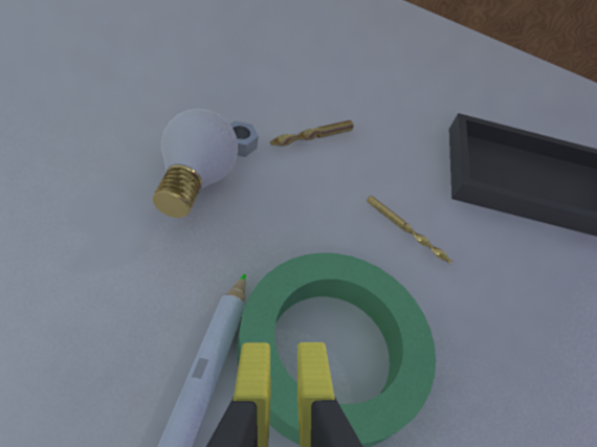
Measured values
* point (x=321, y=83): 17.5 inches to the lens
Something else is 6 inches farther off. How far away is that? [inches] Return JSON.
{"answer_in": 23.5}
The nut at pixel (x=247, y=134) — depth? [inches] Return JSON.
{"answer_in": 14.6}
